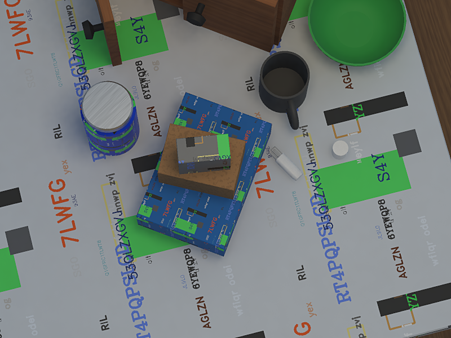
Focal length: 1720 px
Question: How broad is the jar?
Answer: approximately 0.07 m

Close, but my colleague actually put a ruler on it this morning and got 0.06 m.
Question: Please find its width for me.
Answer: 0.06 m

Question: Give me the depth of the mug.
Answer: approximately 2.03 m

